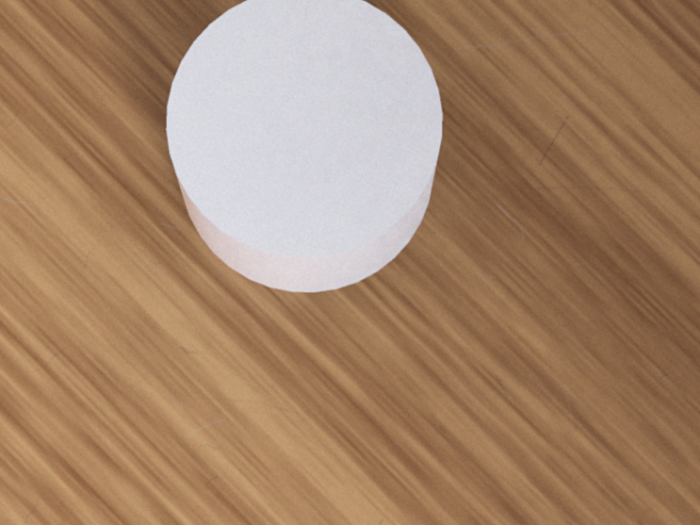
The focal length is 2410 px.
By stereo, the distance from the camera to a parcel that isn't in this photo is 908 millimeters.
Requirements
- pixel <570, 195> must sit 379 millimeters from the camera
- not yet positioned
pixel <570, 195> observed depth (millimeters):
515
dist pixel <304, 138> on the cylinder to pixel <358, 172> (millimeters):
13
